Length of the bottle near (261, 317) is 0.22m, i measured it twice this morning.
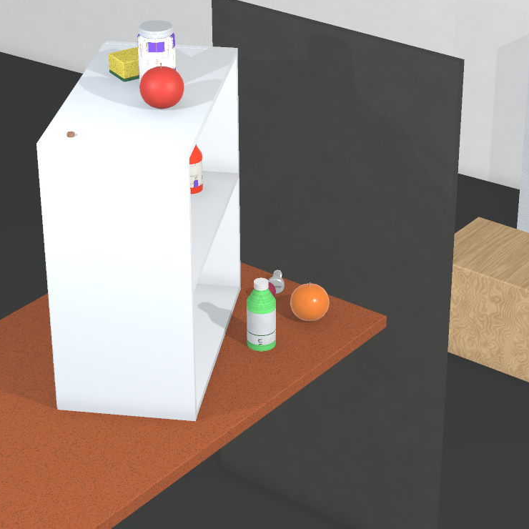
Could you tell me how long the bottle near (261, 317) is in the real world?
It's 0.22m long.

